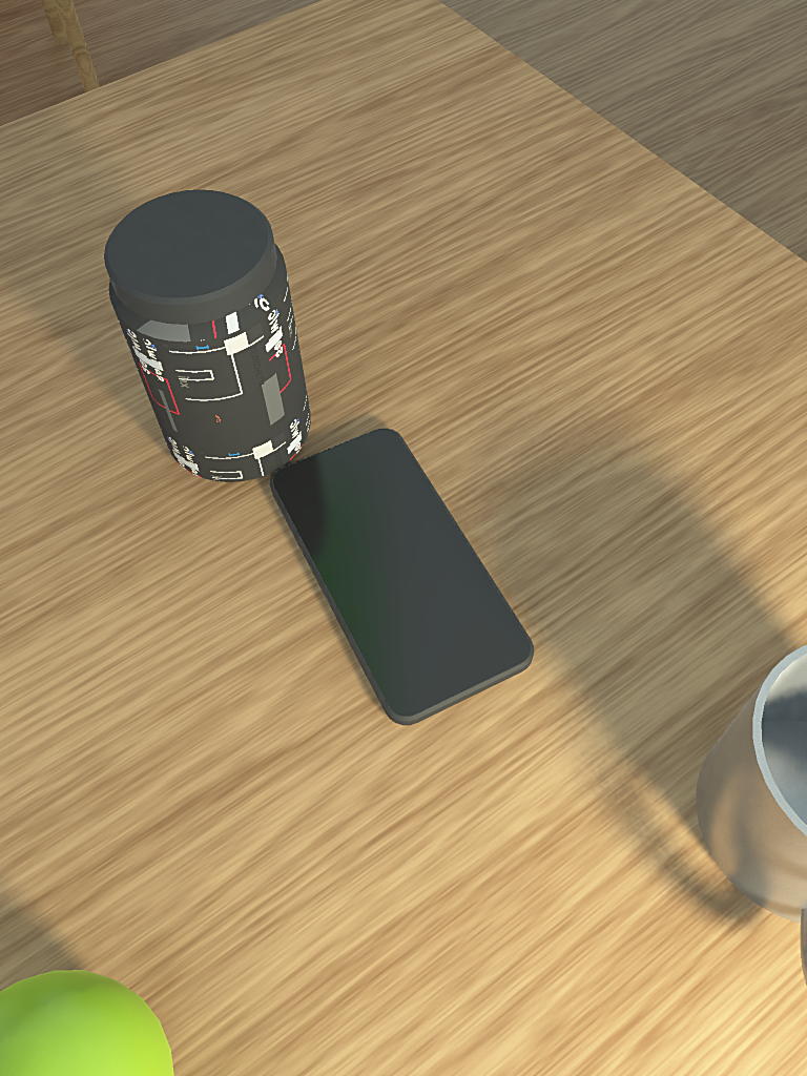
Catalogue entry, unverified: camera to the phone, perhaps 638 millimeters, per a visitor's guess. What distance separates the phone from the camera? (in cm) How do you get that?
True size ≈ 7.5 cm
Opposite edges: (330, 606), (464, 537)
Size in pixels = √((464 - 330)² + (606 - 537)²) = 151 px
Focal length ≈ 920 px
Depth = focal length · true size / size in pixels = 920 · 7.5 / 151 = 45.7 cm
